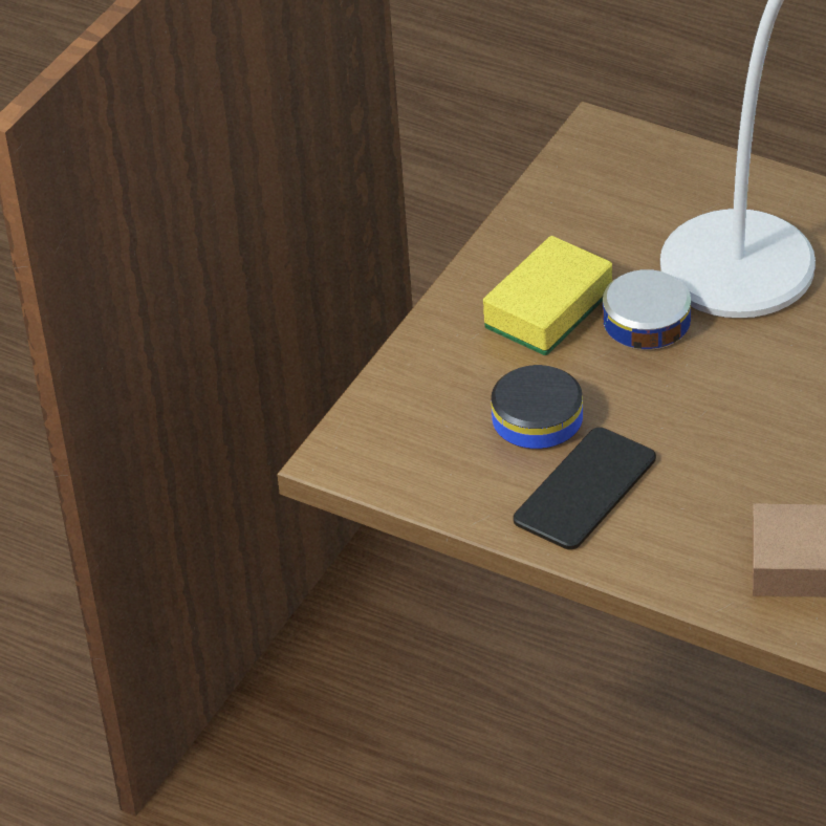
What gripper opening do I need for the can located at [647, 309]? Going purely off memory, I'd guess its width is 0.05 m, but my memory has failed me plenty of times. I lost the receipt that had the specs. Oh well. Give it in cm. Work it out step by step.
Depth: about 290.8 cm
Edge pixels: (603, 309), (690, 309)
Size in the image = 690 - 603 = 87 px
Focal length: about 3030 px
Actual size = depth * size in the image / focal length = 290.8 * 87 / 3030 = 8.3 cm
